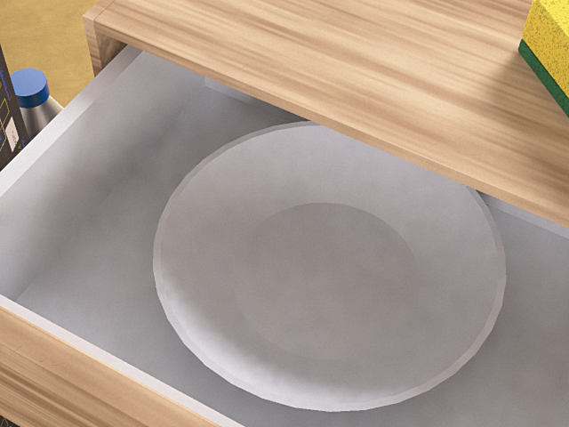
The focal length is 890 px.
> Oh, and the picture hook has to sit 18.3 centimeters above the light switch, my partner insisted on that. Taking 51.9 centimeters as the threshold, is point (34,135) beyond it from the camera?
Yes
